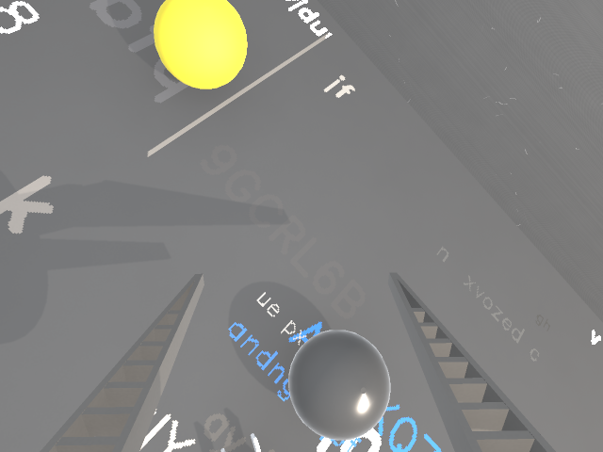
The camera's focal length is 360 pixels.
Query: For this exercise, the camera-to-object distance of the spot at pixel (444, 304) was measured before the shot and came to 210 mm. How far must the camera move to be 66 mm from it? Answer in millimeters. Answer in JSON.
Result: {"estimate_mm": 144}
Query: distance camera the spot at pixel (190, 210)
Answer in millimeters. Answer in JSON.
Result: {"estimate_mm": 174}
